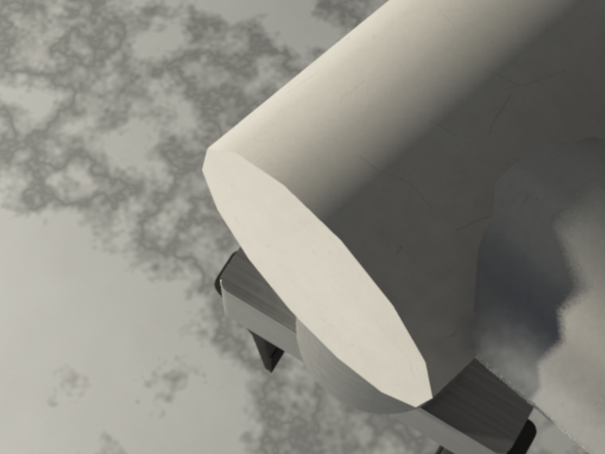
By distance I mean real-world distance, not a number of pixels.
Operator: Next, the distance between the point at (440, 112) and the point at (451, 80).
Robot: 0.6cm
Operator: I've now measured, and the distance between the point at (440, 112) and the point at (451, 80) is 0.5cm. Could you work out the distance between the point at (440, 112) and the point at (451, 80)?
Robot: 0.5cm
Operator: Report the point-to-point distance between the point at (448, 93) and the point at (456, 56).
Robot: 0.6cm
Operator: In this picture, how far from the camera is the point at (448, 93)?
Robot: 18cm
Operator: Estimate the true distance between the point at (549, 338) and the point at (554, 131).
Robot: 2.8cm
